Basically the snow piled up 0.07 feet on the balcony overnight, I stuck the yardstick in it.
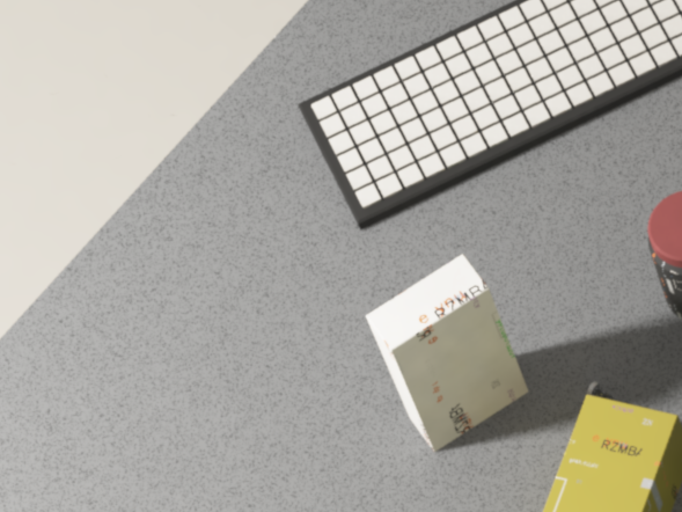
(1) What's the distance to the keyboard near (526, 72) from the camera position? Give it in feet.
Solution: ~14.1 feet
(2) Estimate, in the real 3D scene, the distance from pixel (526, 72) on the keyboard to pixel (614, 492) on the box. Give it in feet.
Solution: ~1.4 feet
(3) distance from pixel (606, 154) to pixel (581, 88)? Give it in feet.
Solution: ~0.2 feet
